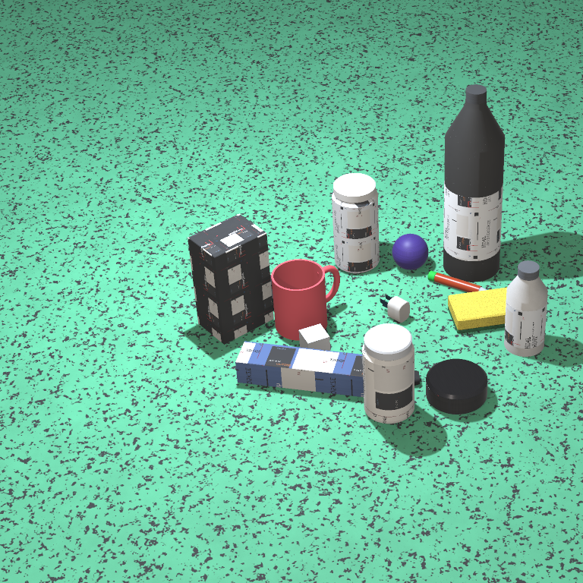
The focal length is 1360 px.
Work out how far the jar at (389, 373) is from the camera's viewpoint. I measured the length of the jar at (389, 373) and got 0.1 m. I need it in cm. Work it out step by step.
Physical size ≈ 10.0 cm (your figure)
Opposite edges: (388, 323), (388, 423)
Size in the image = 423 − 323 = 100 px
Distance = focal length × physical size ÷ size in the image = 1360 × 10.0 ÷ 100 = 136.0 cm
